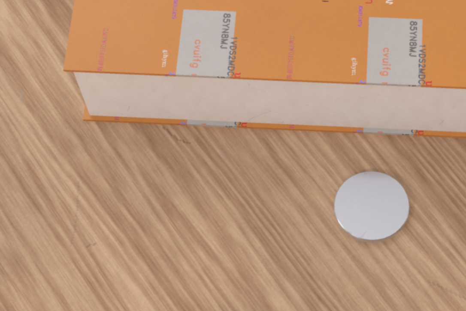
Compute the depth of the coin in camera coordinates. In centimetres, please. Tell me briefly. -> Somewhere near 34.8 cm.
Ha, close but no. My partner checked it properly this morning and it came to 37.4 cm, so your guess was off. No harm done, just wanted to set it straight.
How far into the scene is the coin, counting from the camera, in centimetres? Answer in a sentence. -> I'll go with the given 37.4 cm.
